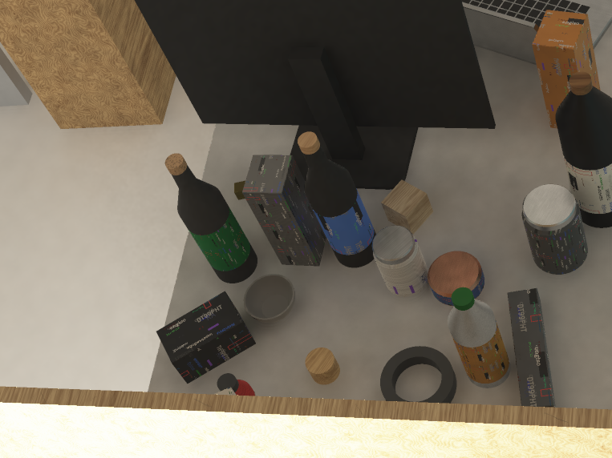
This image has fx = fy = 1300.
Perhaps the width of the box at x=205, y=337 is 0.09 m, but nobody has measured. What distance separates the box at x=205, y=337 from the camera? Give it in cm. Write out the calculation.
Actual span ≈ 13.1 cm
Edge pixels: (170, 358), (241, 316)
Apparent span = √((241 − 170)² + (358 − 316)²) = 82 px
Distance from the camera = focal length × actual span / apparent span = 1300 × 13.1 / 82 = 207.7 cm
